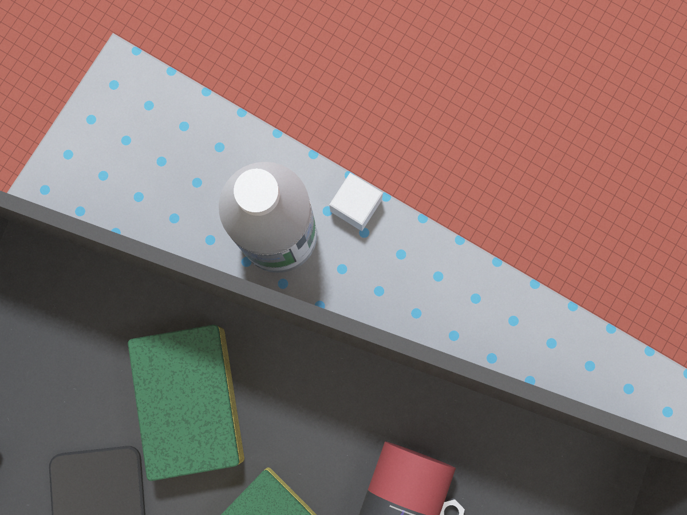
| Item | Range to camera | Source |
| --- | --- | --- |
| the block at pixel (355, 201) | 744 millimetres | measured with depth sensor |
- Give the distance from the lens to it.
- It's 744 millimetres away.
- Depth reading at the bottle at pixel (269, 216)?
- The depth is 621 millimetres.
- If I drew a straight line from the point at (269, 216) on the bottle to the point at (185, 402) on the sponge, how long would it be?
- I get 182 millimetres.
